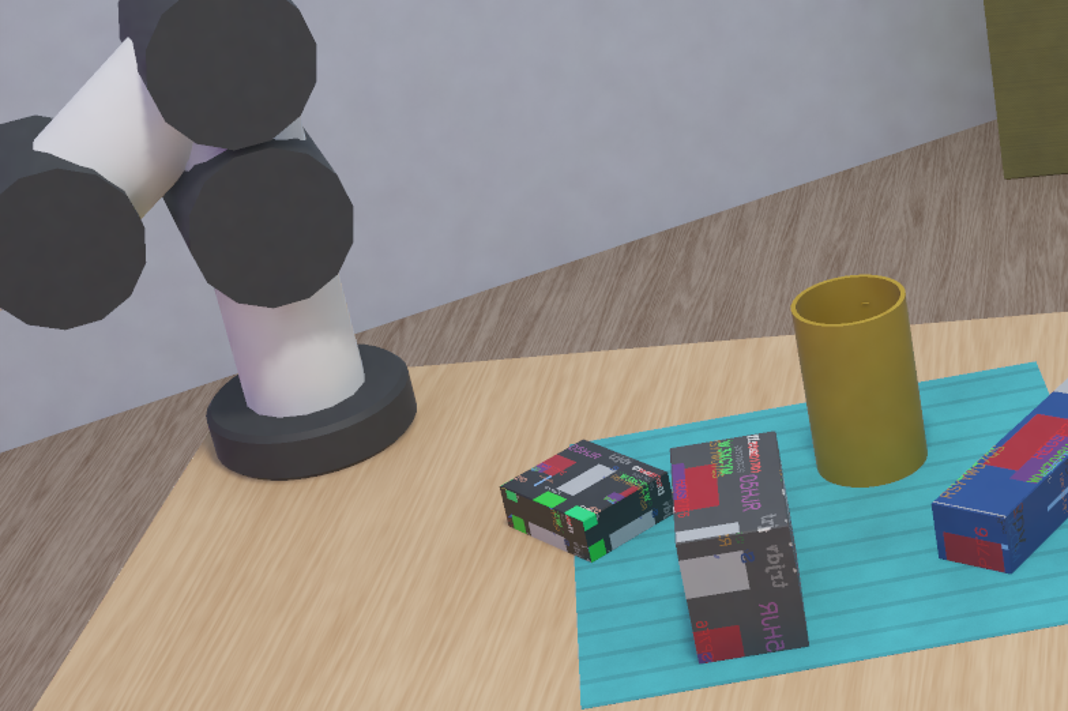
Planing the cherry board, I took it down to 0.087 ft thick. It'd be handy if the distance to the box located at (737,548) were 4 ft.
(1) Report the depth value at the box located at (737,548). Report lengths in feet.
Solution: 4.7 ft
